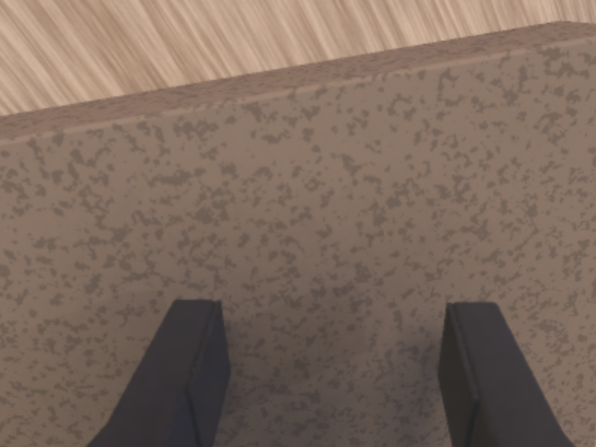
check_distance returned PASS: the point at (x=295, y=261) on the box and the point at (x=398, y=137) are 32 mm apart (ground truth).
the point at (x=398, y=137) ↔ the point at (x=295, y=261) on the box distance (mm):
32
